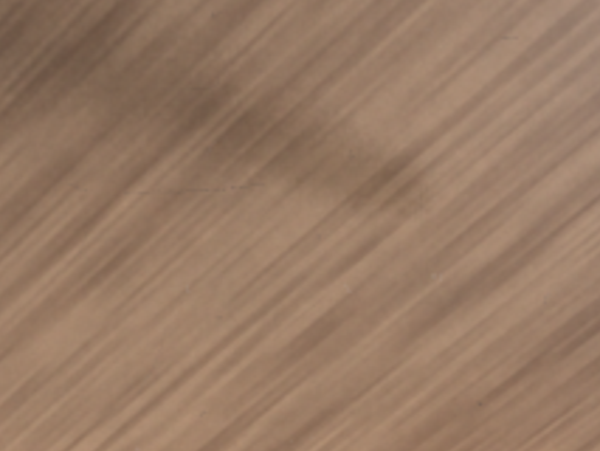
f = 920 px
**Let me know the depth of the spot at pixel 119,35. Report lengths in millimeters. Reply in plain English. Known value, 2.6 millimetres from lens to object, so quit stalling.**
That 2.6 millimetres doesn't fit this picture. I'd estimate 180 millimetres.

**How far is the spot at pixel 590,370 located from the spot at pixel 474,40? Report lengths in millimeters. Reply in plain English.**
Roughly 85 millimetres in a straight line.

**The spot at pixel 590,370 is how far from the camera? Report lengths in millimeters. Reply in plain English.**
About 218 millimetres.

